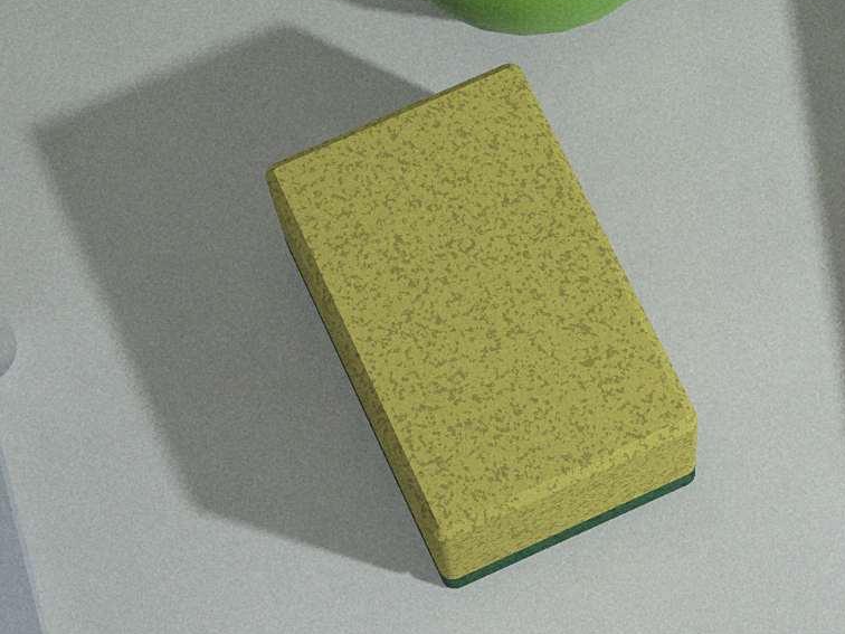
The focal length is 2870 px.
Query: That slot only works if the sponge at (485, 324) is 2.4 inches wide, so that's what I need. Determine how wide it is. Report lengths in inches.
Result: It measures about 2.3 inches.
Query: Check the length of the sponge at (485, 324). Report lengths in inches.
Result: 3.6 inches, roughly.
